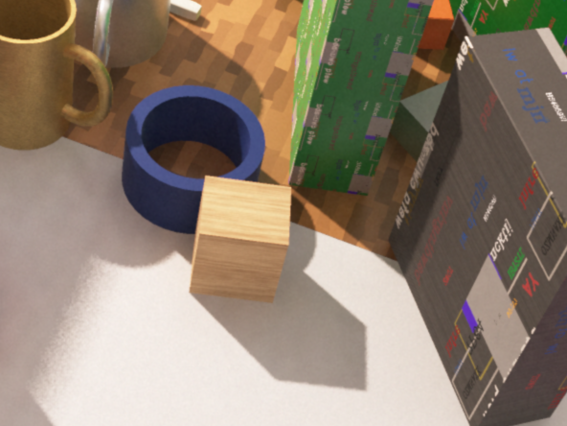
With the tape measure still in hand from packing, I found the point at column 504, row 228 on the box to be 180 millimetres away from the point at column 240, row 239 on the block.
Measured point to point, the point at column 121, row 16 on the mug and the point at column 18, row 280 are 232 millimetres apart.
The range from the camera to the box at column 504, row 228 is 767 millimetres.
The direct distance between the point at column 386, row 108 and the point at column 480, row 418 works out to 229 millimetres.
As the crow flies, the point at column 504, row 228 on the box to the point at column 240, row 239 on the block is 180 millimetres.
